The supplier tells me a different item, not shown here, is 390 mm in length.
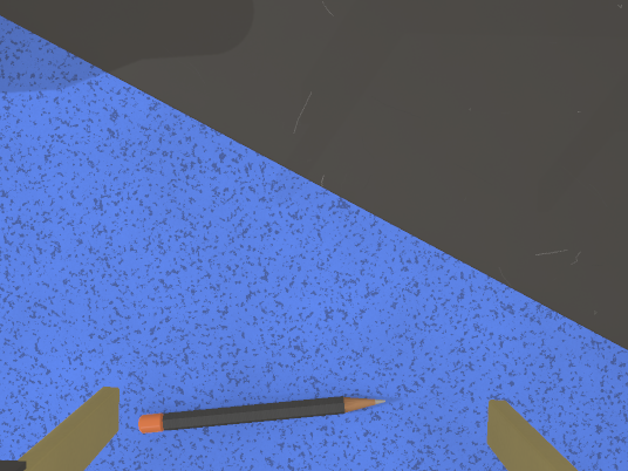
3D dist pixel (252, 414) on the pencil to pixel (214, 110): 119 mm
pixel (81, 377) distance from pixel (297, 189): 114 mm
